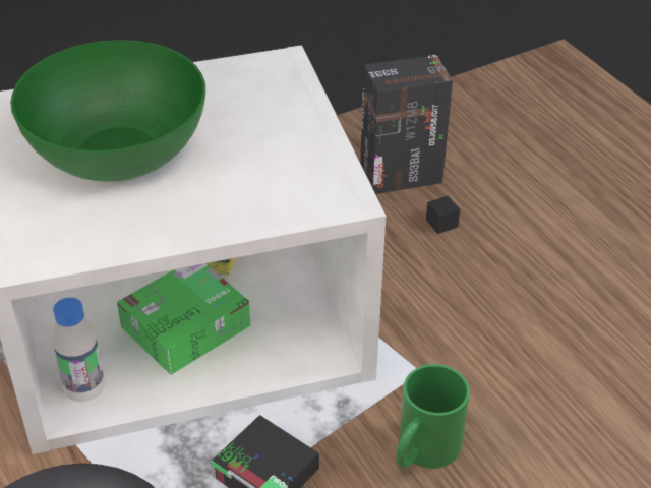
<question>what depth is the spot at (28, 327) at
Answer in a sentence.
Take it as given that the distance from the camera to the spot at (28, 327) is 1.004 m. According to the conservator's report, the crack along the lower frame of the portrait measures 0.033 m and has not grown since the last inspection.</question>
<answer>The spot at (28, 327) is at a depth of 1.004 m.</answer>
